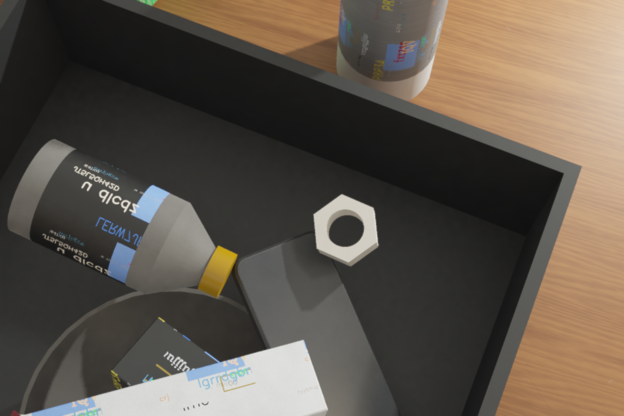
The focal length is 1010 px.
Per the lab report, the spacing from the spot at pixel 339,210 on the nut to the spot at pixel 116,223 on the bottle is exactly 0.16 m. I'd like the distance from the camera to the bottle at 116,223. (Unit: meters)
0.67
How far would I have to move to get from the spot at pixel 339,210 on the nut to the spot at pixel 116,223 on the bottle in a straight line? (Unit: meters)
0.16
